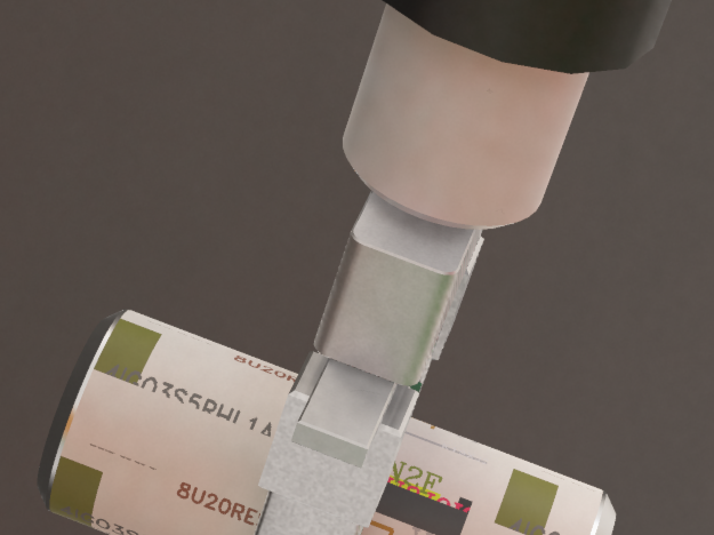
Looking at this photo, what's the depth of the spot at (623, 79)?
~1.024 m

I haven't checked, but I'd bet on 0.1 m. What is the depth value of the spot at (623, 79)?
~1.024 m

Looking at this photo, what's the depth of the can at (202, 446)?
~0.672 m

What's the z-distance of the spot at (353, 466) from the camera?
~0.631 m

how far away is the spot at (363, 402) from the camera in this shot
~0.619 m

